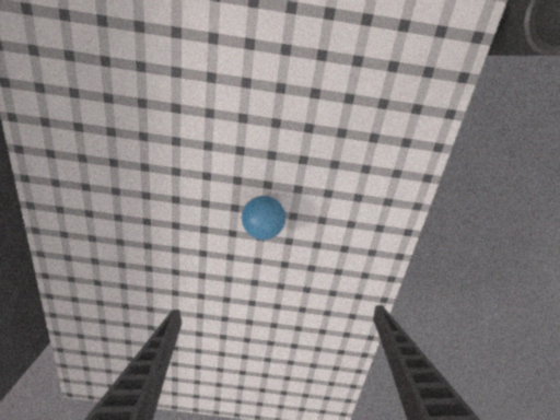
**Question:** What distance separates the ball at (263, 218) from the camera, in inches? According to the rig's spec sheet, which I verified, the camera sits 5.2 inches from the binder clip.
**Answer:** 17.6 inches

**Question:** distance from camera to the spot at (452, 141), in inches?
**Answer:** 17.9 inches

